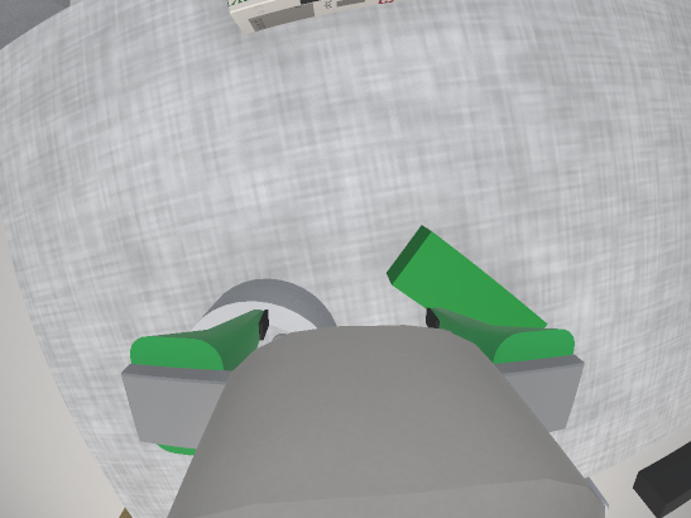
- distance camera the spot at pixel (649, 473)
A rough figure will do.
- 113cm
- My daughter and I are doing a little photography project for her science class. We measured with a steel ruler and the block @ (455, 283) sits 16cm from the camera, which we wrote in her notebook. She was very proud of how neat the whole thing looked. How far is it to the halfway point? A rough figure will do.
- 8cm
